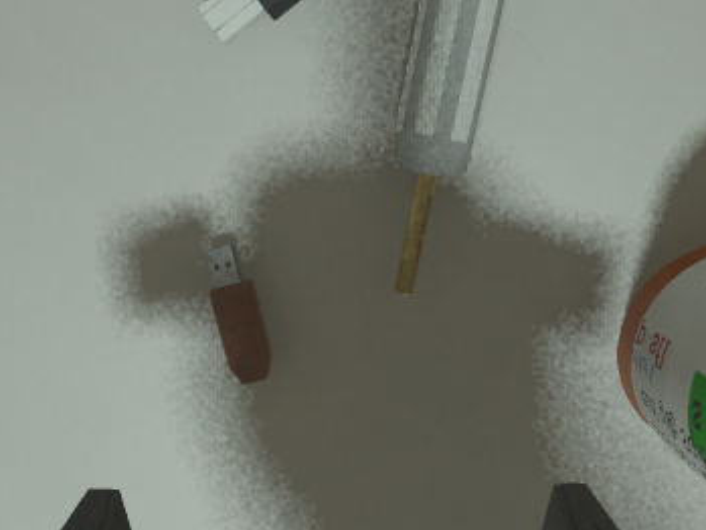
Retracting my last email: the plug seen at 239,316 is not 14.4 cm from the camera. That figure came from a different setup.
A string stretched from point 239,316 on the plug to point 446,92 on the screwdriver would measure 8.6 cm.
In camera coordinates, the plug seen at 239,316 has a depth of 22.8 cm.
